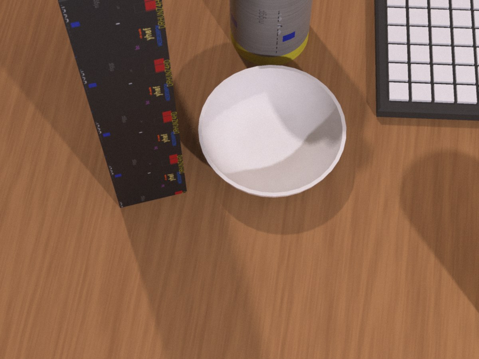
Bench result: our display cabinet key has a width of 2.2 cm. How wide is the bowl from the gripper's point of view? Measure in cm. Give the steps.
Depth ≈ 76.5 cm
Edge pixels: (198, 131), (345, 131)
Apparent span = 345 − 198 = 147 px
Focal length ≈ 950 px
Actual span = depth × apparent span ÷ focal length = 76.5 × 147 ÷ 950 = 11.8 cm
